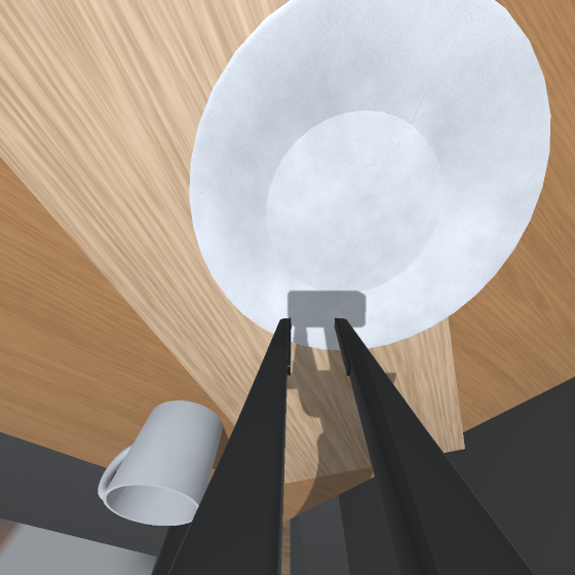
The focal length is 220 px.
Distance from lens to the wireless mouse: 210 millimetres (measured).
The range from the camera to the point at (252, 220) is 163 millimetres.
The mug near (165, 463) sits 212 millimetres from the camera.
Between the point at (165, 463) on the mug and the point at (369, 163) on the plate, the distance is 307 millimetres.
